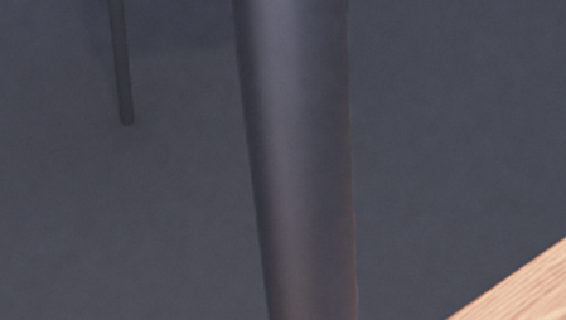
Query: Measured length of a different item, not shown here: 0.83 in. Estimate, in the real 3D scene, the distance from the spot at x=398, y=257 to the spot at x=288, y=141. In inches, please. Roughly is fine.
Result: 67 in
